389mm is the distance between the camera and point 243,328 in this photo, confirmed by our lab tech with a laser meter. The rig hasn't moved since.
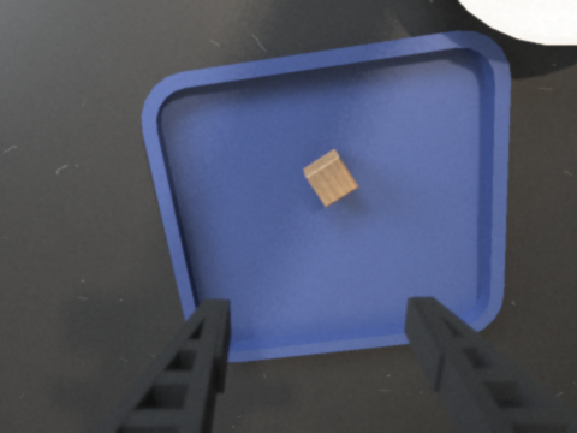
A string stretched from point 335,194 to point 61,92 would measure 213mm.
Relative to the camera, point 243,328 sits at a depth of 389mm.
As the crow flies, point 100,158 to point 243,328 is 183mm.
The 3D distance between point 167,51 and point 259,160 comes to 101mm.
